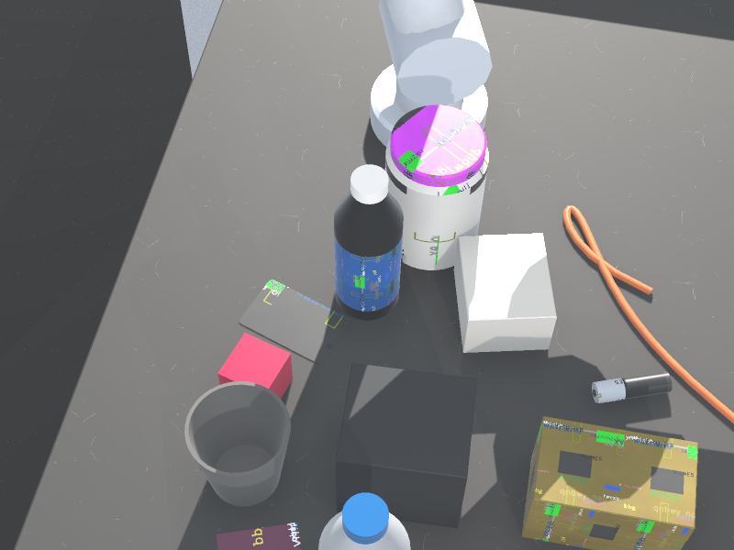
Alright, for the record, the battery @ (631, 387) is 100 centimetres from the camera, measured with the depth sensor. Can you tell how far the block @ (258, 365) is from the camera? Approximately 97.8 centimetres.
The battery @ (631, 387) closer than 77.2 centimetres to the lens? No.
